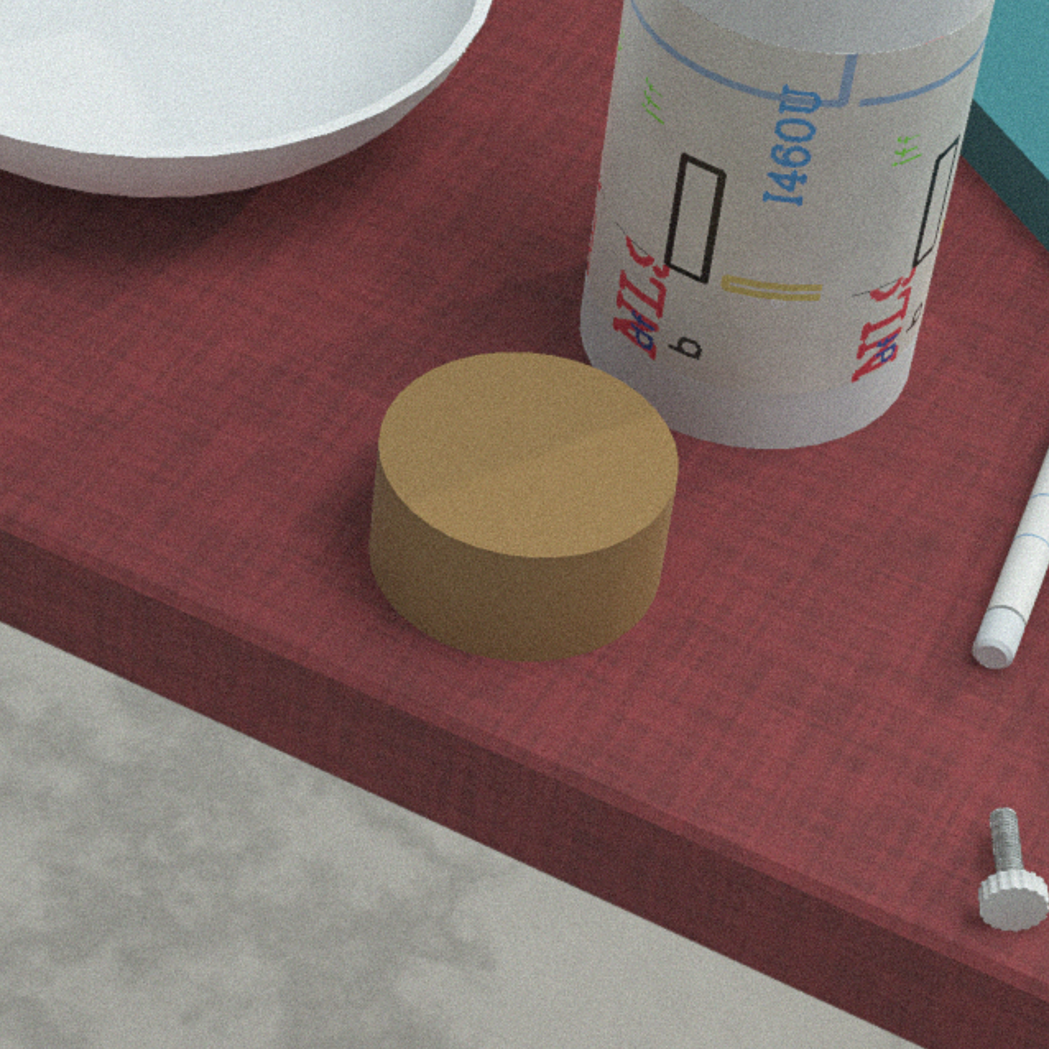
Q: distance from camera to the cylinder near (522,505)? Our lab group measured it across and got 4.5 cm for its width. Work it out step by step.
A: Real span = 4.5 cm (from the question)
Edges: (376, 488), (668, 525)
Span in pixels = sqrt((668 - 376)**2 + (525 - 488)**2) = 294 px
Focal length ~ 3540 px
Depth = focal length * real span / span in pixels = 3540 * 4.5 / 294 = 54.2 cm
